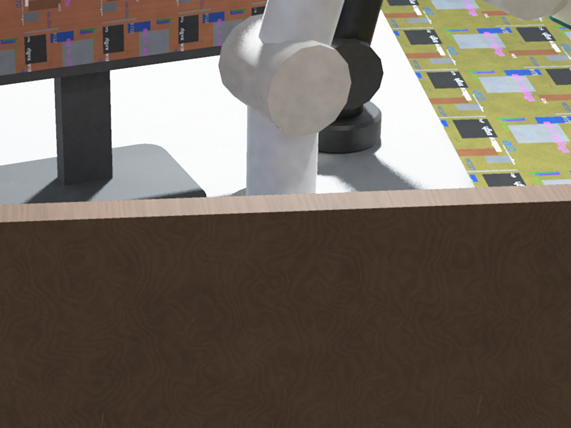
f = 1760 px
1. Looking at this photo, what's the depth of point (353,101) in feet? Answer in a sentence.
I'd say 6.6 ft.
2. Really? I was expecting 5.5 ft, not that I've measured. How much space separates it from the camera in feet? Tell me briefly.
Approximately 6.6 ft.
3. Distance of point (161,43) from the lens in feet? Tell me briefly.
About 6.1 ft from the camera.
